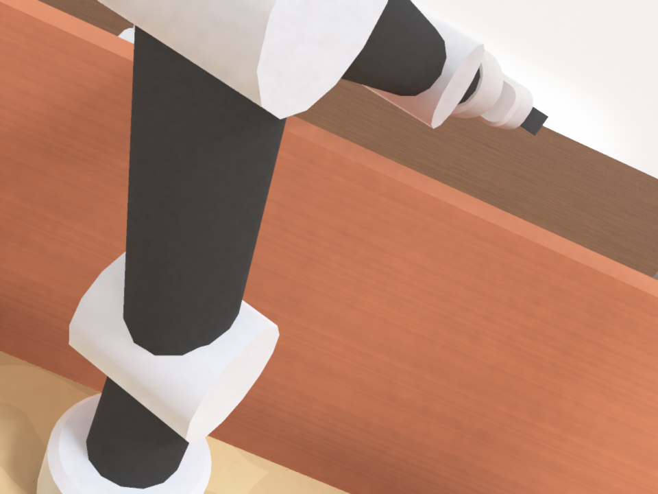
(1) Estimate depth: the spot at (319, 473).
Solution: about 0.447 m
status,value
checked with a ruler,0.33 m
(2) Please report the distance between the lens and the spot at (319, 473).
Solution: 0.33 m
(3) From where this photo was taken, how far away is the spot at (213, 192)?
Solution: about 0.146 m
